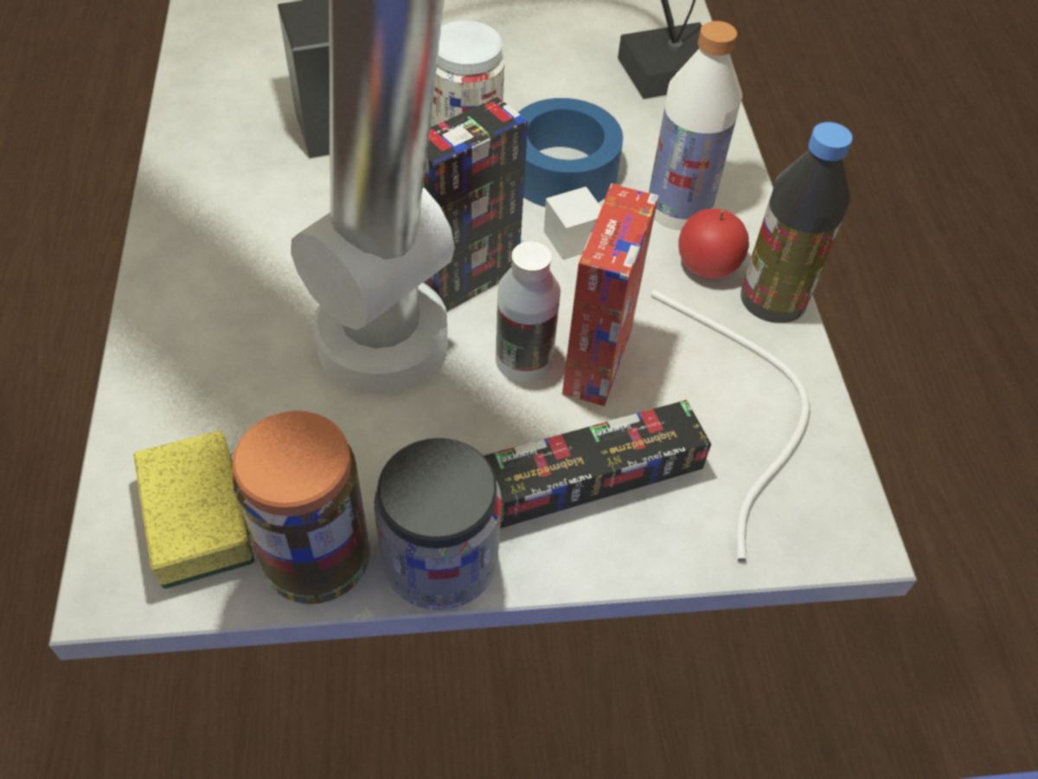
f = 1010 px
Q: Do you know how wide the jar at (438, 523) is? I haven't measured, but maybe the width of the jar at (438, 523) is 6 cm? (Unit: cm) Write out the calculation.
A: Distance ~ 67.4 cm
Opposite edges: (376, 524), (499, 524)
Apparent size = 499 - 376 = 123 px
True size = distance * apparent size / focal length = 67.4 * 123 / 1010 = 8.2 cm
